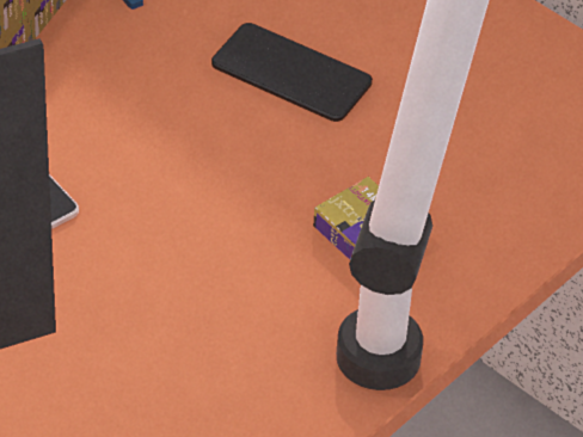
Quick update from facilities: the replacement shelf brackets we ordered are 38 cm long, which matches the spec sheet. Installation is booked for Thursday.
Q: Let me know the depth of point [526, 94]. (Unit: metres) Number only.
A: 2.47
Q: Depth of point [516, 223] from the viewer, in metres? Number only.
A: 2.35
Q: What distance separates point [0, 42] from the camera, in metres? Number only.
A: 2.41
